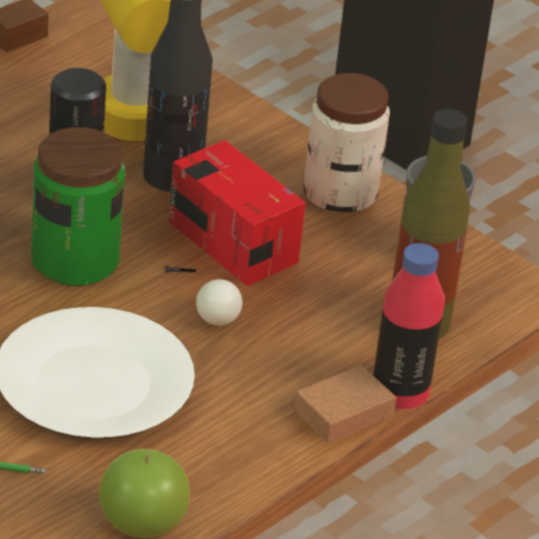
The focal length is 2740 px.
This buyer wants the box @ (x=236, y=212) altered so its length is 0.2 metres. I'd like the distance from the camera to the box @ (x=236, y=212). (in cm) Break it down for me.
Actual size ≈ 15.3 cm
Edge pixels: (174, 161), (298, 262)
Size in pixels = √((298 − 174)² + (262 − 161)²) = 160 px
Depth = focal length × actual size ÷ size in pixels = 2740 × 15.3 ÷ 160 = 262.0 cm
